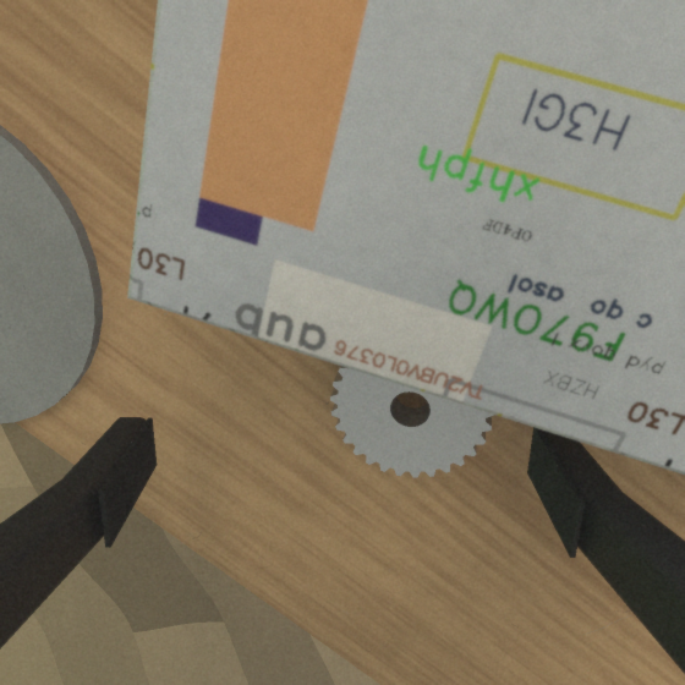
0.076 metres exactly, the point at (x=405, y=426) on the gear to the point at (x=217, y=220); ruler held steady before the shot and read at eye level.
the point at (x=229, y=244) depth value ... 0.058 metres
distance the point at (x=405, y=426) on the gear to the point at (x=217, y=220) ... 0.076 metres
